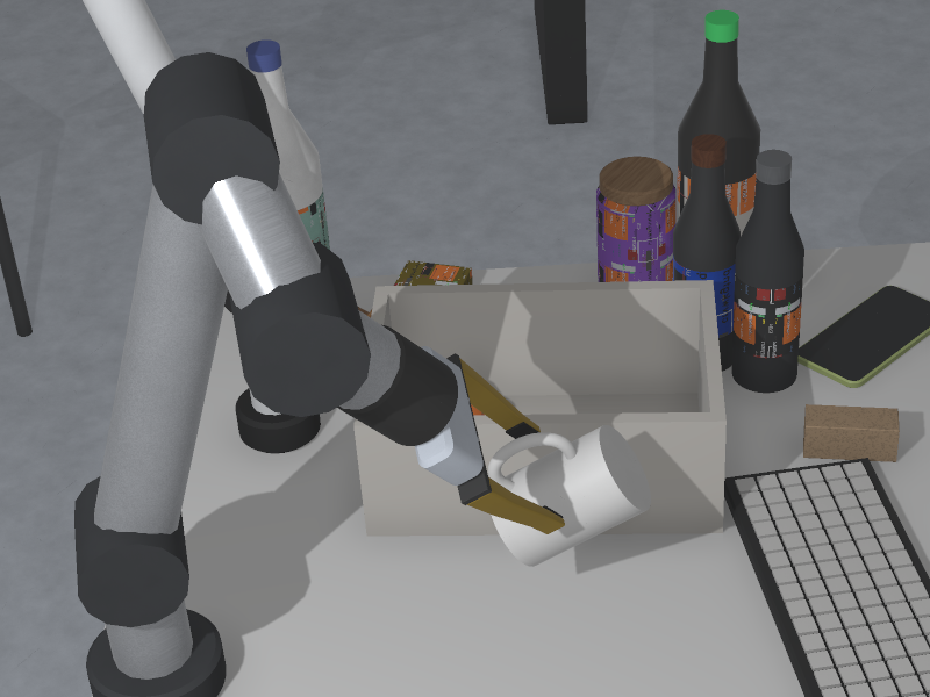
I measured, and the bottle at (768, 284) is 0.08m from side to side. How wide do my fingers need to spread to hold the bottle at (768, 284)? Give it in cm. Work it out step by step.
Real span = 8.0 cm, as given
So the width is 8.0 cm.
